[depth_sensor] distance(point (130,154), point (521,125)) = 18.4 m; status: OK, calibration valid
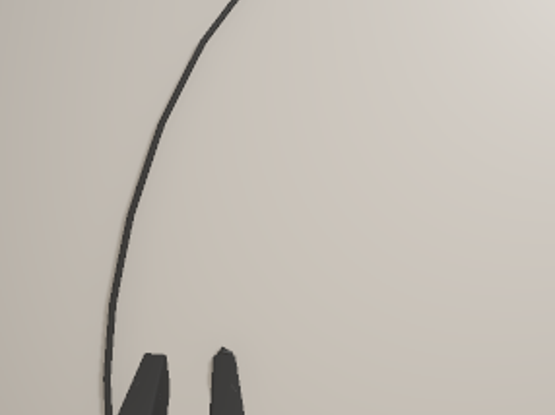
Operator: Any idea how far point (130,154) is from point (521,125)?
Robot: Roughly 18.4 cm. The 18.4 m figure must have the wrong number or unit.
